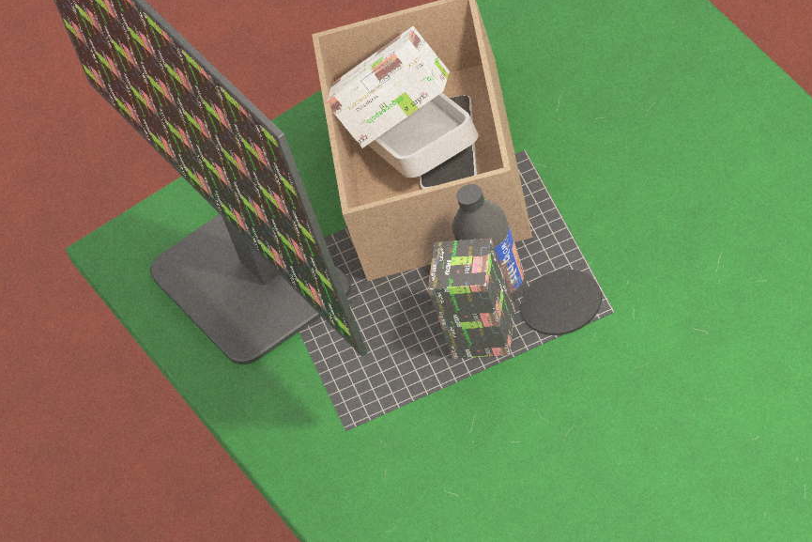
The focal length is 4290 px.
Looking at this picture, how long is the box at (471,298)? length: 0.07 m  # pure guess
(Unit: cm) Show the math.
Depth ≈ 487.2 cm
Edge pixels: (452, 241), (490, 355)
Size in pixels = √((490 − 452)² + (355 − 241)²) = 120 px
Actual size = depth × size in pixels ÷ focal length = 487.2 × 120 ÷ 4290 = 13.6 cm
